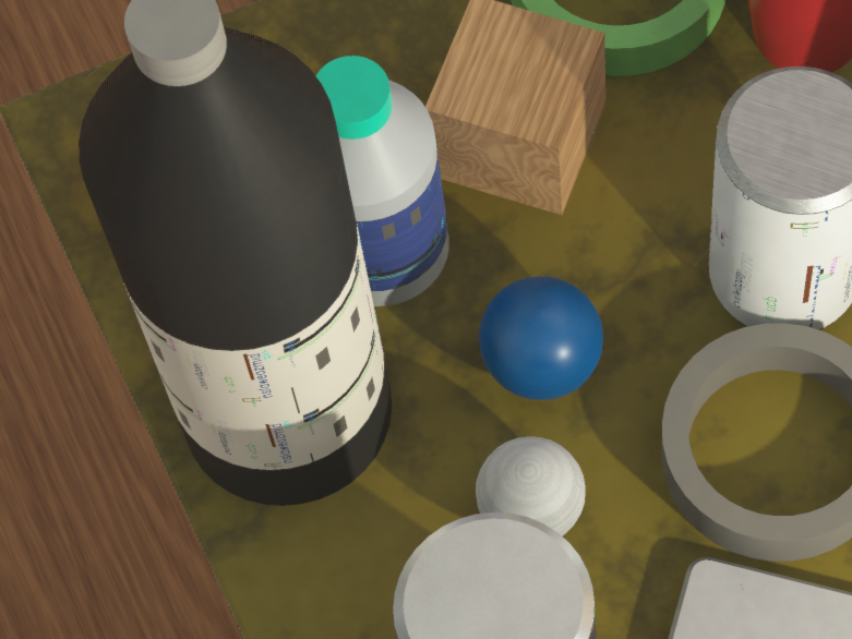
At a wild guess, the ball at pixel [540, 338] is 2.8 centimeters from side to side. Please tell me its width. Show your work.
Distance from the camera ≈ 110.9 cm
Edges: (479, 338), (602, 338)
Size in pixels = 602 − 479 = 123 px
Focal length ≈ 2690 px
Physical size = distance from the camera × size in pixels / focal length = 110.9 × 123 / 2690 = 5.1 cm
